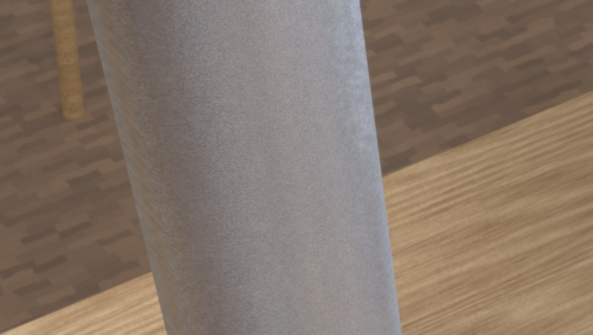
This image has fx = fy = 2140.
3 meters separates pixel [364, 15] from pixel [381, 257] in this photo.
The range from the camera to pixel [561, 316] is 1.74 meters.
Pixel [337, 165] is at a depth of 0.88 meters.
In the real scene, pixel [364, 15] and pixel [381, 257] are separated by 3 meters, point to point.
